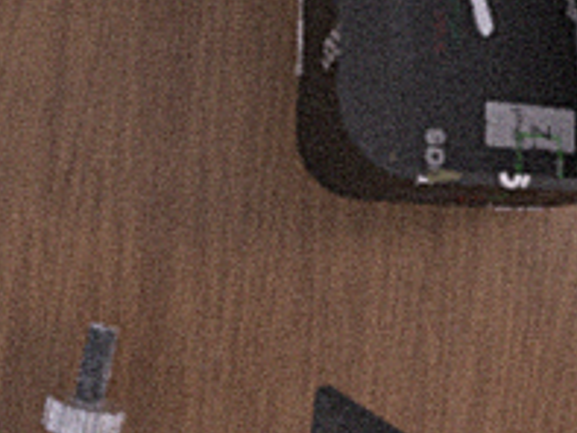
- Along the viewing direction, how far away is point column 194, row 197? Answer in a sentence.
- In camera coordinates, point column 194, row 197 has a depth of 21cm.
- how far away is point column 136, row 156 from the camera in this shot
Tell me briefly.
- The depth at point column 136, row 156 is 20.7cm.
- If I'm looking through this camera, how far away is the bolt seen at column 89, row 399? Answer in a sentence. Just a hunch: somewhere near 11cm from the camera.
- Along the camera's viewing axis, the bolt seen at column 89, row 399 is 18.6cm out.
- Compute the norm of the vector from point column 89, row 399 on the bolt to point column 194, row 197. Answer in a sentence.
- In the real scene, point column 89, row 399 on the bolt and point column 194, row 197 are separated by 7.1cm, point to point.
